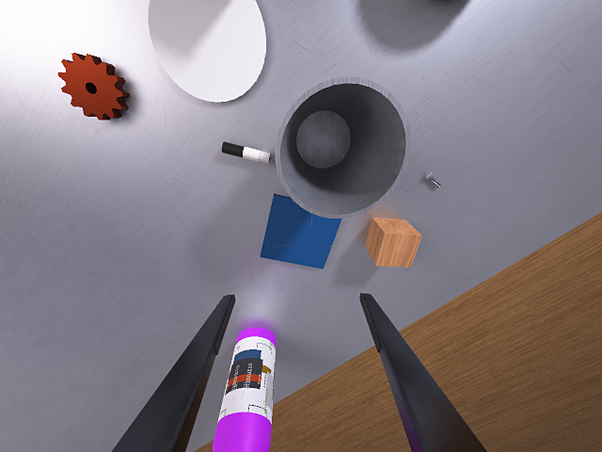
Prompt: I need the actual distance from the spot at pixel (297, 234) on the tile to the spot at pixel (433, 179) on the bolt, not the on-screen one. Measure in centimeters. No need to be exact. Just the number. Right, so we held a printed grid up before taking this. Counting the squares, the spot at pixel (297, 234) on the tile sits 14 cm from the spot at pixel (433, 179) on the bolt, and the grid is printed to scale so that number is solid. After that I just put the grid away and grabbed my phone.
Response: 14

